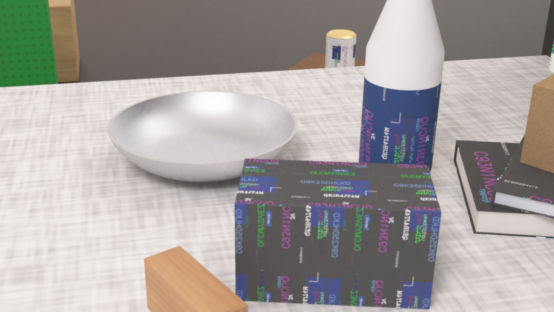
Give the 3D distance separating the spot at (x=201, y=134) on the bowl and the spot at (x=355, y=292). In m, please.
Straight line: 0.304m.

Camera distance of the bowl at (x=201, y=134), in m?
The depth is 0.744m.

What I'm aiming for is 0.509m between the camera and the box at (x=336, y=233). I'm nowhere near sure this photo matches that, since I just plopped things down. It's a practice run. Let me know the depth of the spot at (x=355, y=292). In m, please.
I'd say 0.493m.

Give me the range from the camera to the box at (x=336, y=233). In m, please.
Maybe 0.474m.

